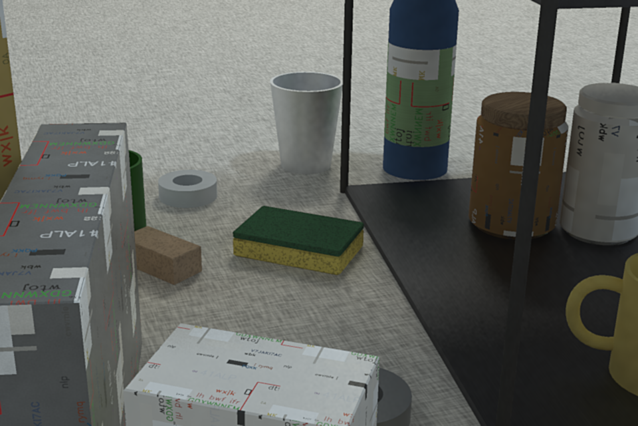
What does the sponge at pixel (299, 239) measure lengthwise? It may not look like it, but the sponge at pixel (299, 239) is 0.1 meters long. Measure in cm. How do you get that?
Actual span ≈ 10.0 cm (from the question)
So the length is 10.0 cm.
